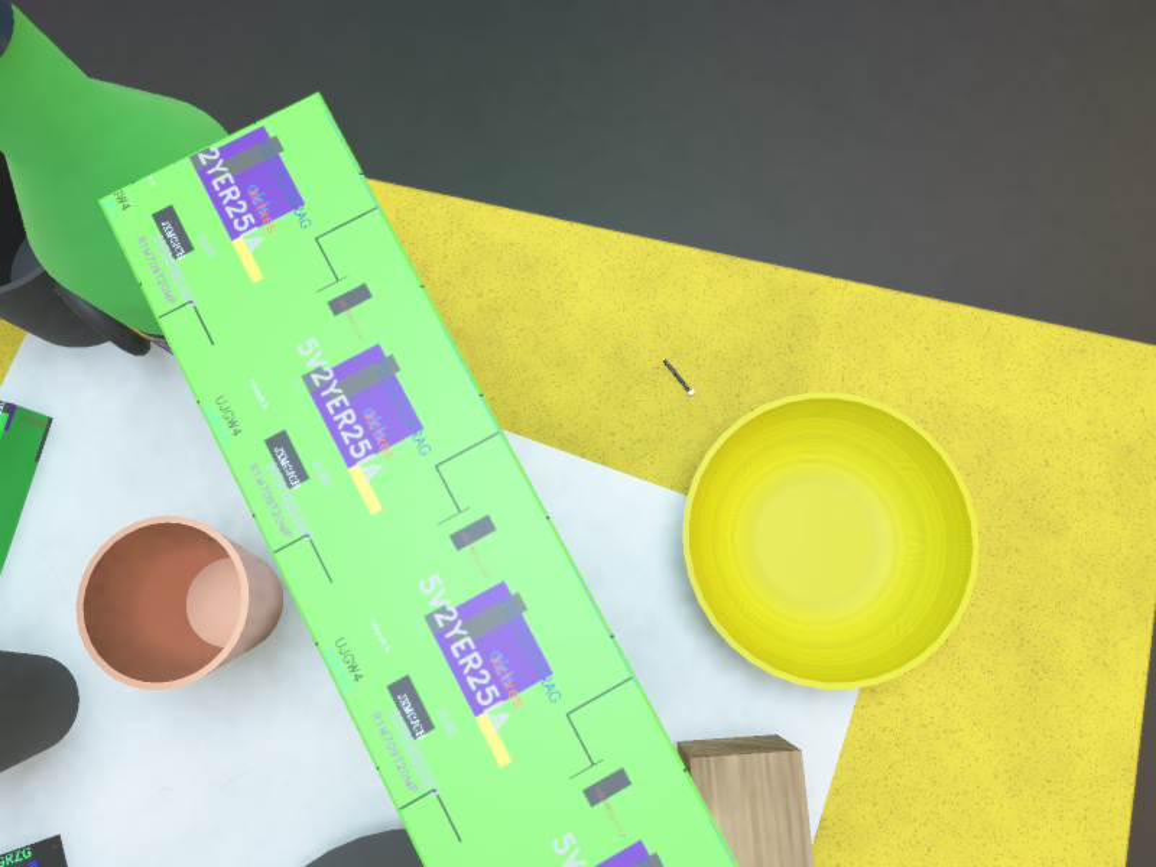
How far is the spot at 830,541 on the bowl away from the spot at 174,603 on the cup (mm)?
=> 327
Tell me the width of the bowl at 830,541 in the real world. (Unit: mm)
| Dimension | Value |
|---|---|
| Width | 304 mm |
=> 304
